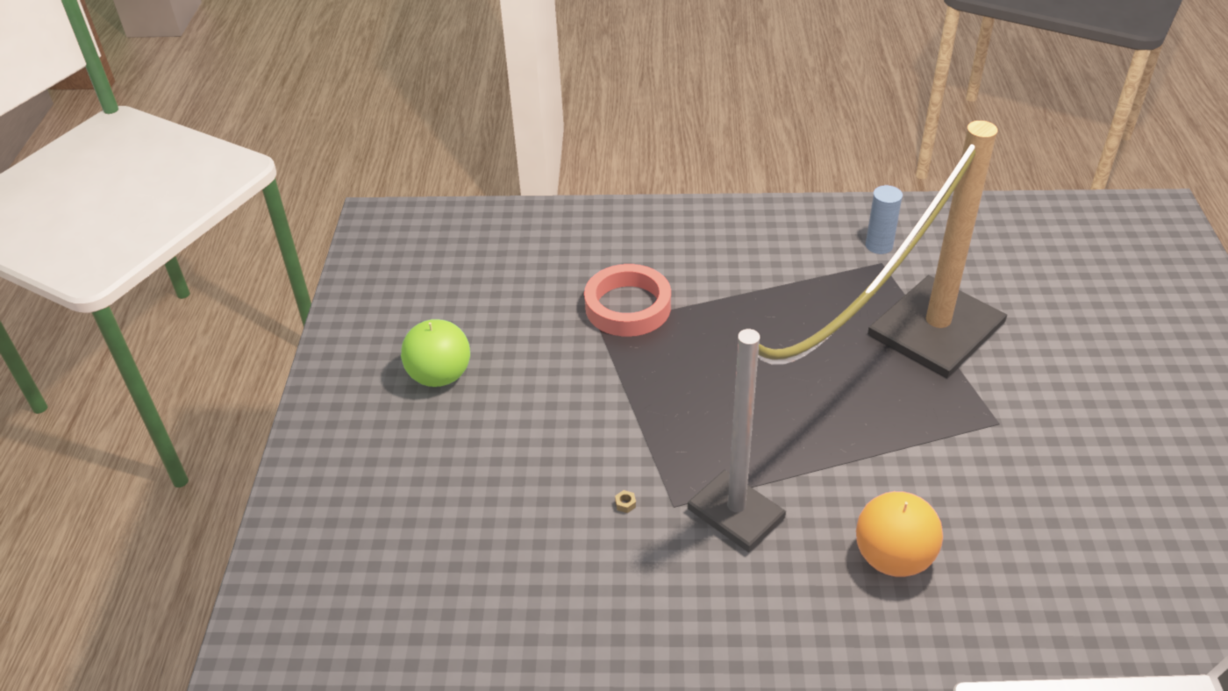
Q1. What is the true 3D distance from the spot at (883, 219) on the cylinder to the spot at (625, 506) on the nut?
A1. About 512 mm apart.

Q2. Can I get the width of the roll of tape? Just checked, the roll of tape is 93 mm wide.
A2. 93 mm, going by the figure you gave.

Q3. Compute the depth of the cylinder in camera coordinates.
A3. 1281 mm.

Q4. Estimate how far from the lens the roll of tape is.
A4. Depth: 1212 mm.

